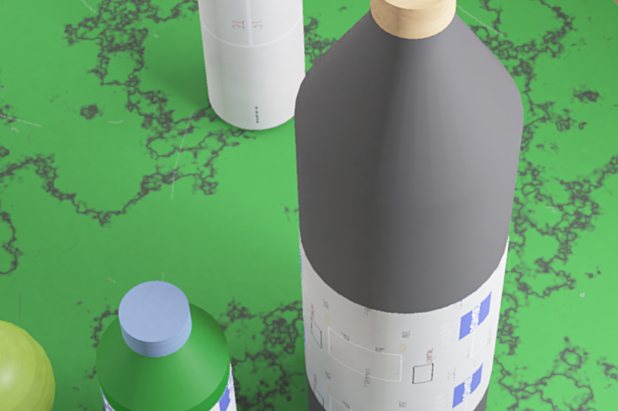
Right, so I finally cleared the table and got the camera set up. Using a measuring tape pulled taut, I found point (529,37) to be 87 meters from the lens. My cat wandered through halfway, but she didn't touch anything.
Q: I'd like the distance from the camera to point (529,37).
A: Roughly 0.999 meters. The 87 meters figure must have the wrong number or unit.
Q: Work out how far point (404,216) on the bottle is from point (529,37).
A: 0.363 meters
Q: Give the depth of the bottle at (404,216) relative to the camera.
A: 0.661 meters
